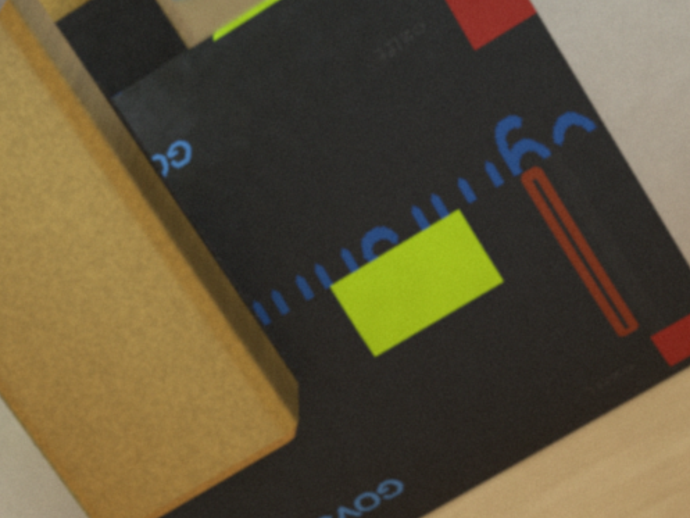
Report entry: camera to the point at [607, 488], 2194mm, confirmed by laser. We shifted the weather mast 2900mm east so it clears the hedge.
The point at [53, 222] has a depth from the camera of 188mm.
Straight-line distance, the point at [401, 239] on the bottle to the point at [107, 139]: 33mm.
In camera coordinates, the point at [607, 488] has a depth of 2194mm.
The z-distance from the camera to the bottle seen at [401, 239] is 206mm.
